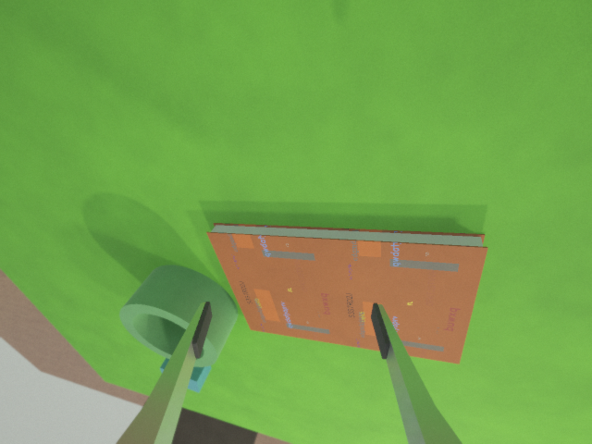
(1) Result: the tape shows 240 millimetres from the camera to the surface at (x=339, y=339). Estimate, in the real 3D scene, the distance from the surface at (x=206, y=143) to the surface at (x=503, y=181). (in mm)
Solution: 147
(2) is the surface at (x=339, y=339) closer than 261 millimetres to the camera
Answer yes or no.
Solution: yes
